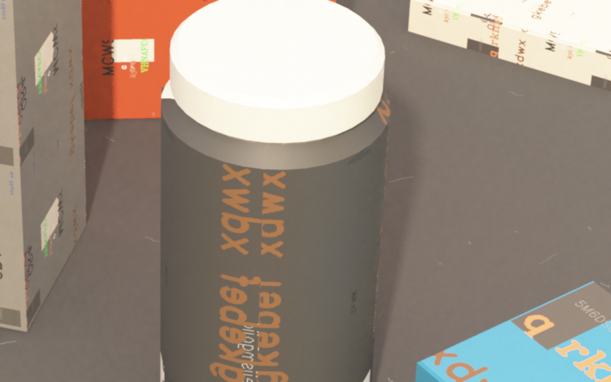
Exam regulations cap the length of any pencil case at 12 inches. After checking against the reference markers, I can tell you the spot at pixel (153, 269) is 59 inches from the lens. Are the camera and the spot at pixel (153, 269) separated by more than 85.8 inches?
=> no
